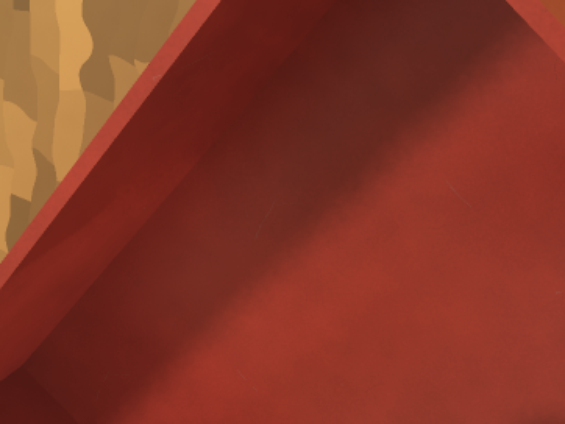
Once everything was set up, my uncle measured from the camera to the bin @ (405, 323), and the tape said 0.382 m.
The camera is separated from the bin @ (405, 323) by 0.382 m.
